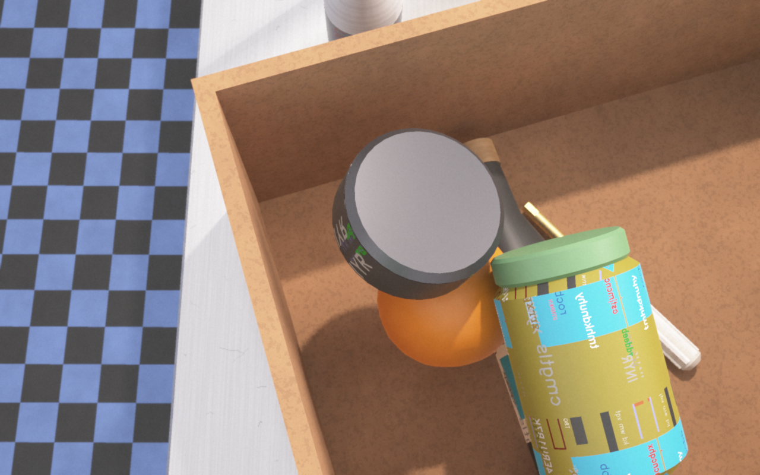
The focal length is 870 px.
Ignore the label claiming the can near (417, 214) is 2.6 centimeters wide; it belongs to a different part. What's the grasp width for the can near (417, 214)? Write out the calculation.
Distance from the camera ≈ 43.1 cm
Endpoints: (347, 171), (488, 259)
Size in pixels = √((488 - 347)² + (259 - 171)²) = 166 px
True size = distance from the camera × size in pixels / focal length = 43.1 × 166 / 870 = 8.2 cm
